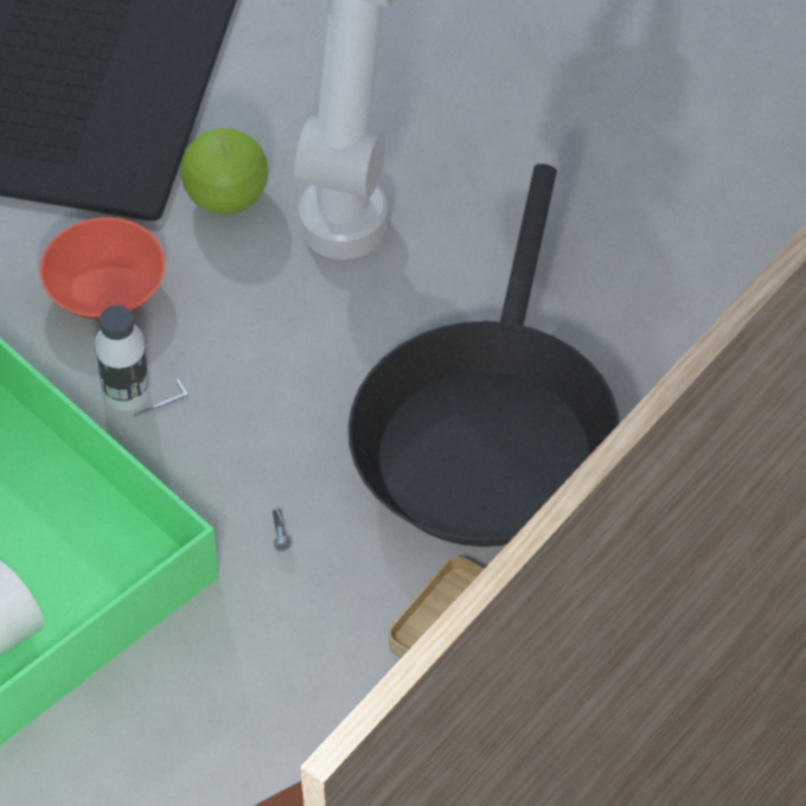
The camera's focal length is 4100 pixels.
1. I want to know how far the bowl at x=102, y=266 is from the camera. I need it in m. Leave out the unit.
3.83
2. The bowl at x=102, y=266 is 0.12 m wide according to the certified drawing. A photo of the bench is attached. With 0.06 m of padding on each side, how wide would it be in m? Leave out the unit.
0.24
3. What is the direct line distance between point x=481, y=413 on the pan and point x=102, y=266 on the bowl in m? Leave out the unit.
0.4
